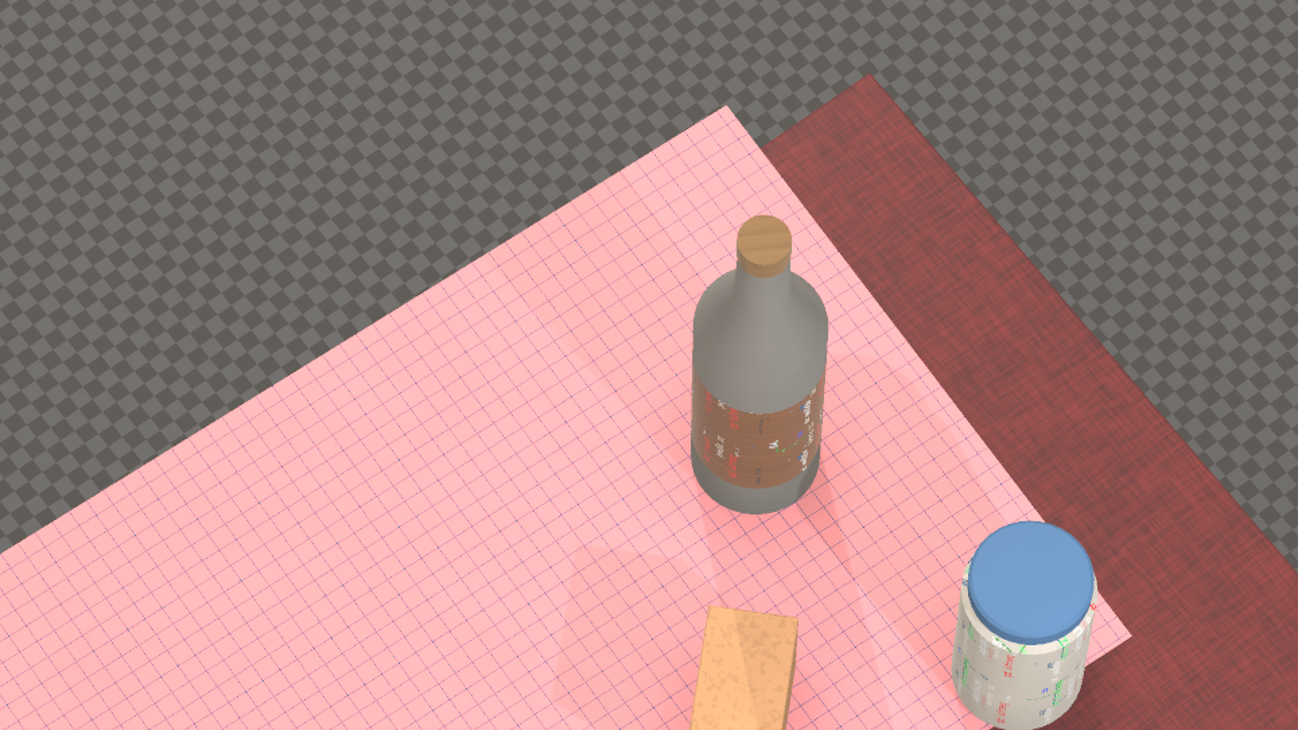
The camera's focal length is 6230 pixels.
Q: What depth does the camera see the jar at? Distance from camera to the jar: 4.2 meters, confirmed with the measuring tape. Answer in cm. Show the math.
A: Depth ≈ 420.0 cm (your figure)
So the depth is 420.0 cm.
